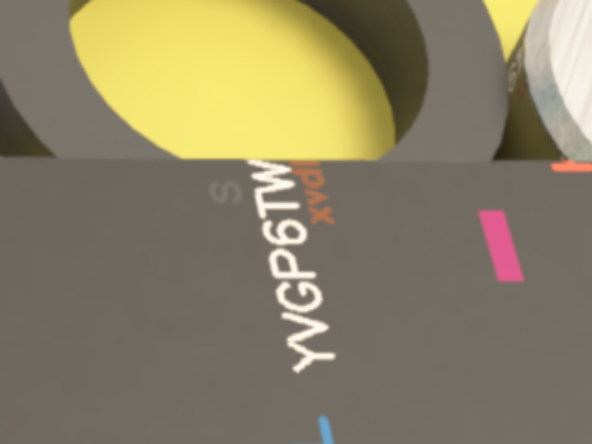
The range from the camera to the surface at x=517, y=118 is 497 mm.
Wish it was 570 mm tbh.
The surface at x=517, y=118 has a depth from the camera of 497 mm.
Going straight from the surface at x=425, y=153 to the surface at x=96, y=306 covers 112 mm.
